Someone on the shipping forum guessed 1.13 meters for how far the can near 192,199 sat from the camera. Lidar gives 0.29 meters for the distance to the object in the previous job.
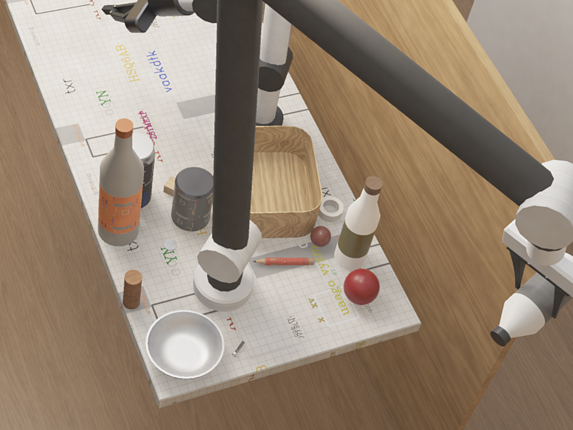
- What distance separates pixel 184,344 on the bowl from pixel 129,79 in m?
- About 0.63 meters, straight-line.
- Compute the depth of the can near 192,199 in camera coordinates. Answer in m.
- I'd say 2.22 meters.
